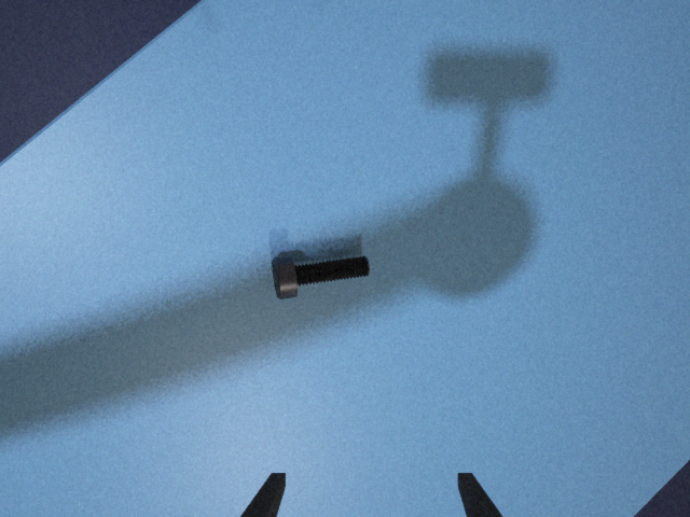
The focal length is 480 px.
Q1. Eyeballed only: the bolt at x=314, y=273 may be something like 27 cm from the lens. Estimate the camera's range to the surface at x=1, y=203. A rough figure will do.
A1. Around 30 cm

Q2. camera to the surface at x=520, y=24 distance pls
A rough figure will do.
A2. Around 36 cm

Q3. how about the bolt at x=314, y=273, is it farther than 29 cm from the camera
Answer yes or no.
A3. Yes

